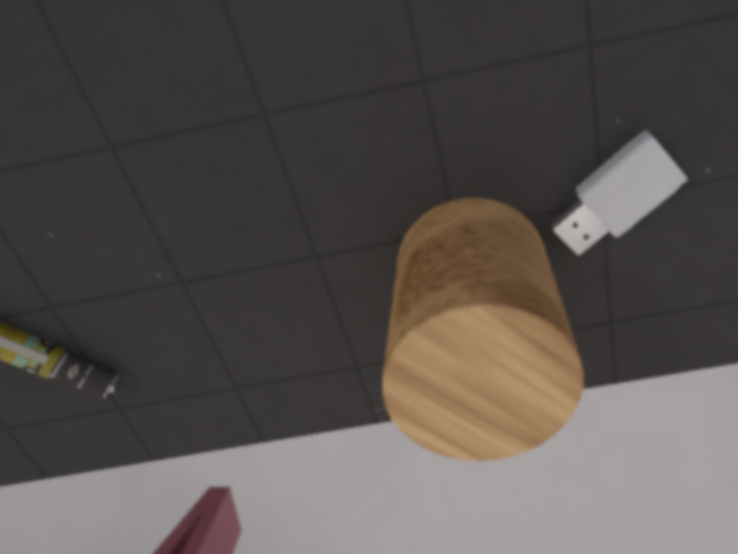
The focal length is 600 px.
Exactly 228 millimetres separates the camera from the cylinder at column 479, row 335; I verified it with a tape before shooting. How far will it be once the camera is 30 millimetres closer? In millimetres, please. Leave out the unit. 198
